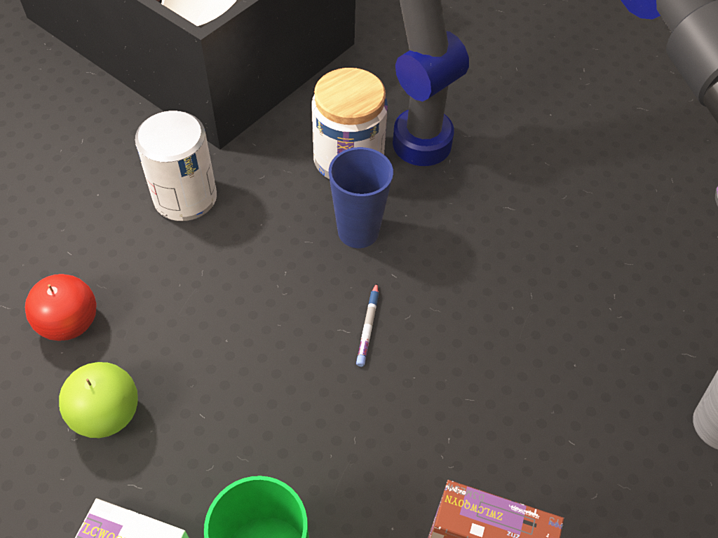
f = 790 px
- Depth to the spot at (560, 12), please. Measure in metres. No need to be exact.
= 1.15
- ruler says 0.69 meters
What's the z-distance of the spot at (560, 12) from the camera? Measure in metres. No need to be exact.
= 0.69
